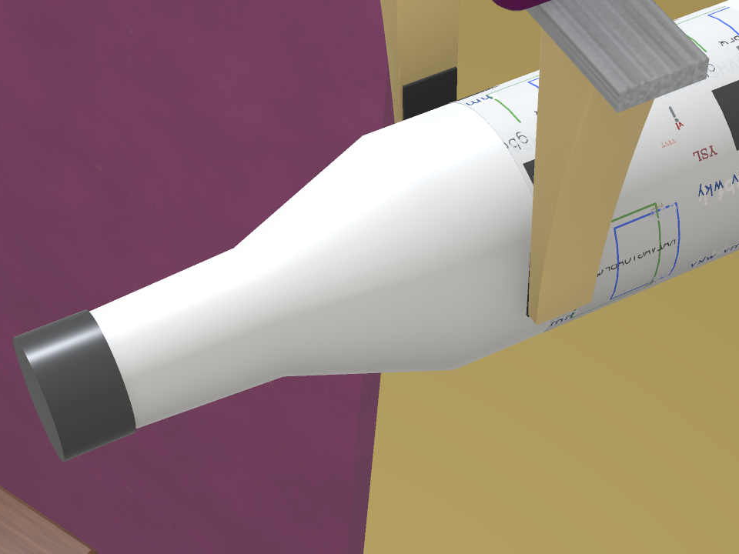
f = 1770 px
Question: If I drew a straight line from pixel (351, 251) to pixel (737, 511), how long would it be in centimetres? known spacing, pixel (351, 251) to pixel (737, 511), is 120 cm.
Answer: 120

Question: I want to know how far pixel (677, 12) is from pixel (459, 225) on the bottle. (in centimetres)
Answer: 159.3

